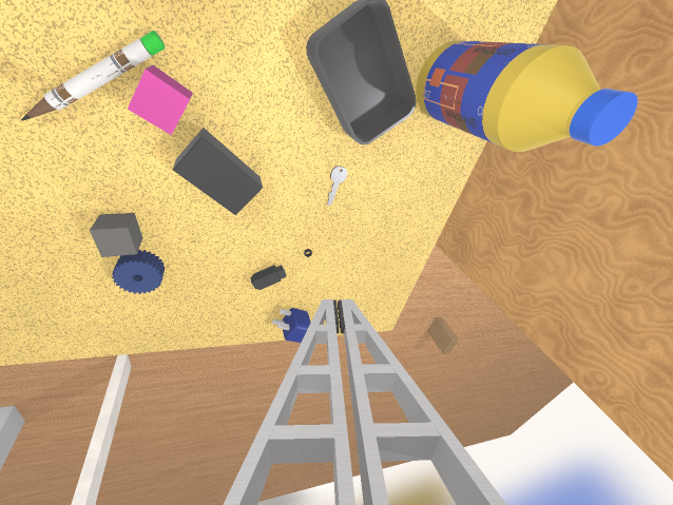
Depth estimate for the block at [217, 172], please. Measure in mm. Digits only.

262

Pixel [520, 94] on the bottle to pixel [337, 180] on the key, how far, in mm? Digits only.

180

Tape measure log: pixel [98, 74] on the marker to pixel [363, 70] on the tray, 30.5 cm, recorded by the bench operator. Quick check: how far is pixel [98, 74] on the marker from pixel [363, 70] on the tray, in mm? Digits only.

305

